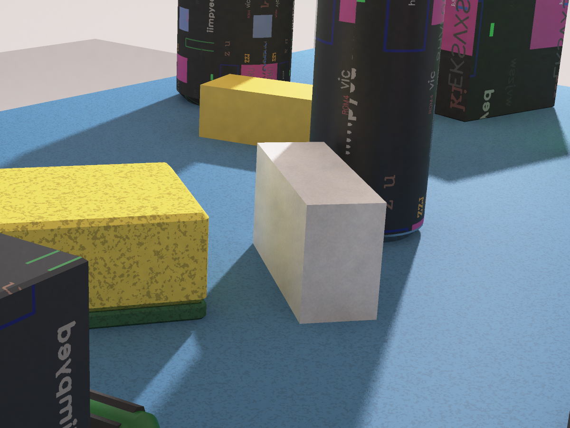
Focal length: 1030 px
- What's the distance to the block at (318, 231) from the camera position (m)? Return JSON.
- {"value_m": 0.348}
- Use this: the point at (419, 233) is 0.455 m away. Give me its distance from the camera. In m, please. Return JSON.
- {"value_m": 0.455}
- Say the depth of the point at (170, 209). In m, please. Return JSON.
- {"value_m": 0.348}
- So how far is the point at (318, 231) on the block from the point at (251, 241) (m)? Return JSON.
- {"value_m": 0.089}
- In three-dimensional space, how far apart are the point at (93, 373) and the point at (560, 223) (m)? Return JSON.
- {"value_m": 0.251}
